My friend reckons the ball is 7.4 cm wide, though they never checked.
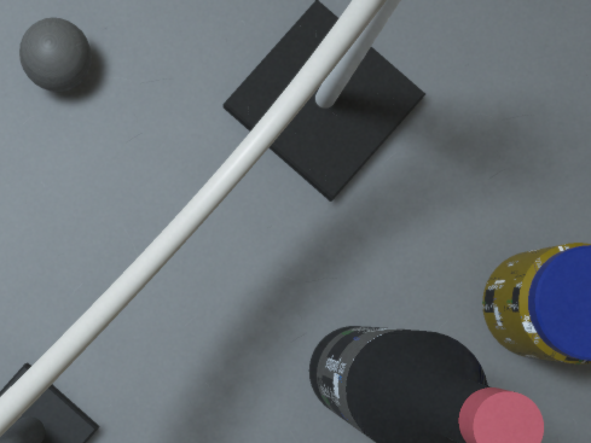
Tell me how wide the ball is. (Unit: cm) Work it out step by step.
Distance ≈ 57.2 cm
Edges: (19, 54), (91, 54)
Apparent size = 91 − 19 = 72 px
Focal length ≈ 730 px
Physical size = distance × apparent size / focal length = 57.2 × 72 / 730 = 5.6 cm
